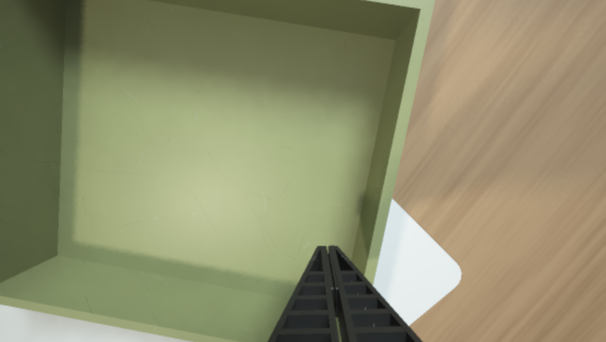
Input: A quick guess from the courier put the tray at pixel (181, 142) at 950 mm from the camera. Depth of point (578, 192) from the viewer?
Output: 174 mm
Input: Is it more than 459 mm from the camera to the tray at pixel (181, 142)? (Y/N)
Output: N
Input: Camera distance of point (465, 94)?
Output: 171 mm
